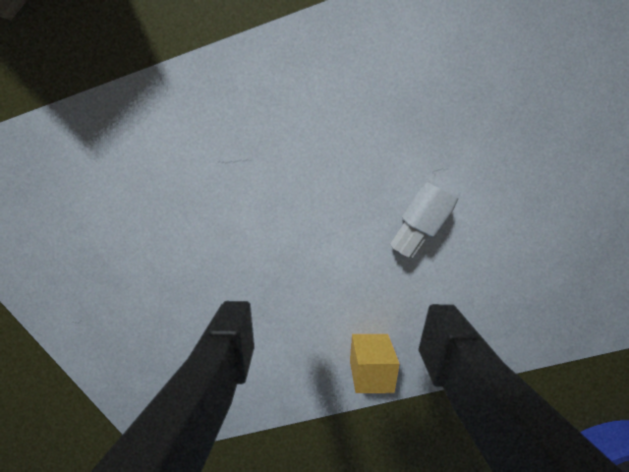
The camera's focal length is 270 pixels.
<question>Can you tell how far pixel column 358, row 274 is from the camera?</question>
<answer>157 mm</answer>
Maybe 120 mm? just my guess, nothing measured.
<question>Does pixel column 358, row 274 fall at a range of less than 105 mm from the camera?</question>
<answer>no</answer>
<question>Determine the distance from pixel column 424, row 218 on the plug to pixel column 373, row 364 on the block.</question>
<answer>86 mm</answer>
